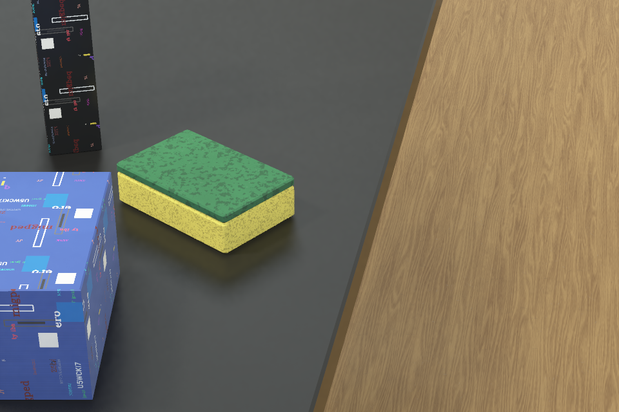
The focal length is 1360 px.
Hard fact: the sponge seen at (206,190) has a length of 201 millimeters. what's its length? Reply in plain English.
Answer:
201 millimeters end to end.
